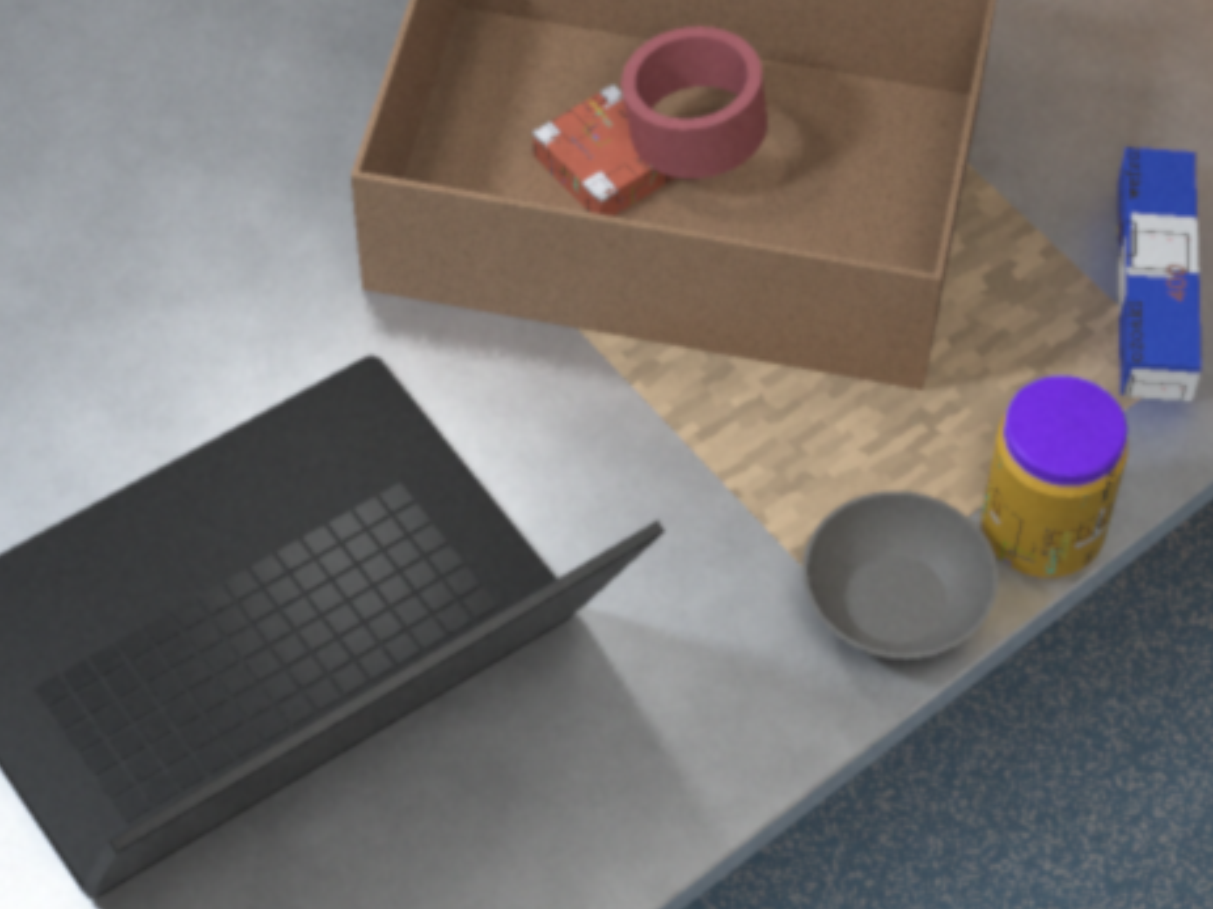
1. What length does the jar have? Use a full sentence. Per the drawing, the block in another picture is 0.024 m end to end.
Along its longest axis, the jar measures 0.13 m.
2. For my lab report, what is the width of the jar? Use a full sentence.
The jar has a width of 0.08 m.
